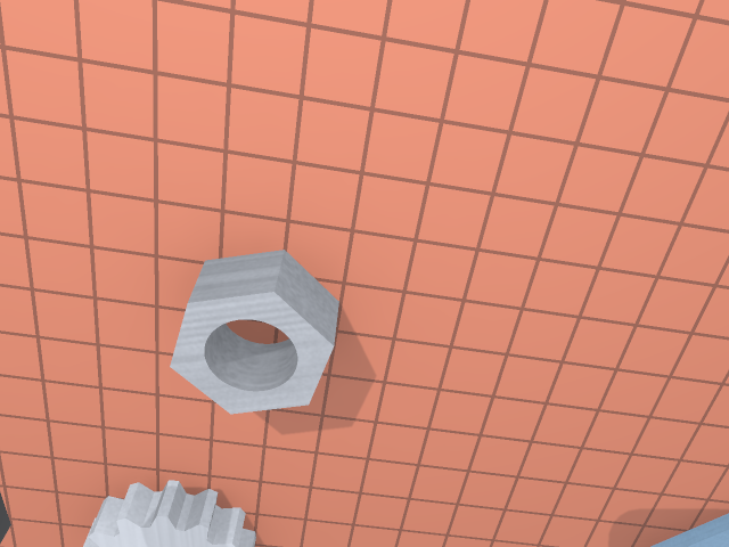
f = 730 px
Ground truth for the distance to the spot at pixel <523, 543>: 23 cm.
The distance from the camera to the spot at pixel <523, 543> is 23 cm.
